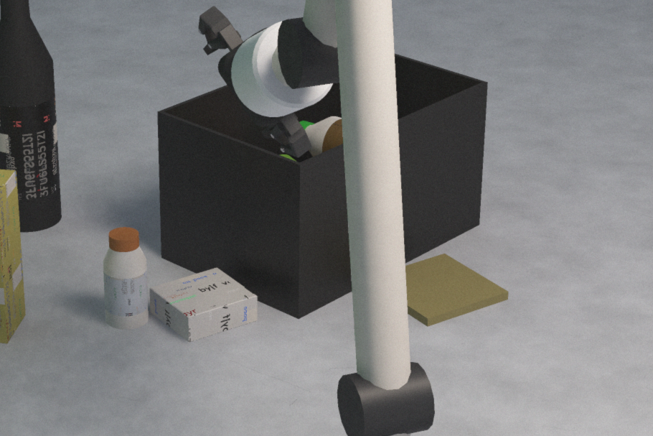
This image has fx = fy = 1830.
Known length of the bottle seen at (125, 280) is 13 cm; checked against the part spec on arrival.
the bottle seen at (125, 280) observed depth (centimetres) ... 227
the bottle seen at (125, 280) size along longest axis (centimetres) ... 13
